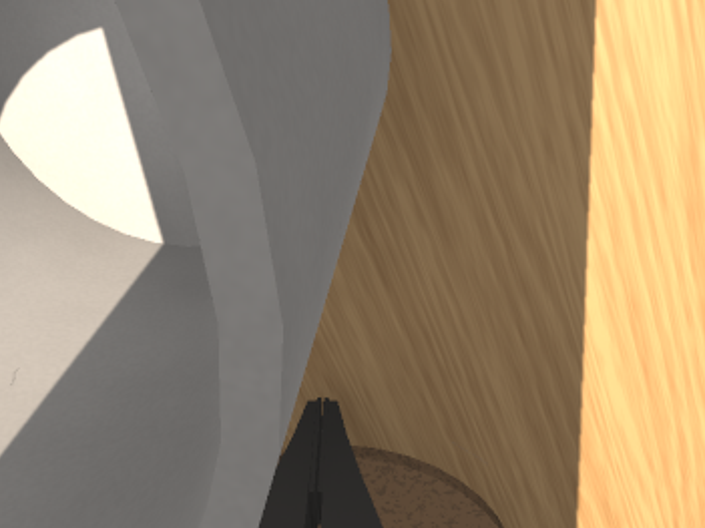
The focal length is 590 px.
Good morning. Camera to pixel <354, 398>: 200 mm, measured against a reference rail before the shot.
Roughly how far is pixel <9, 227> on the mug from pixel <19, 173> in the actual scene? 22 mm
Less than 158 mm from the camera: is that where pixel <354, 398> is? no
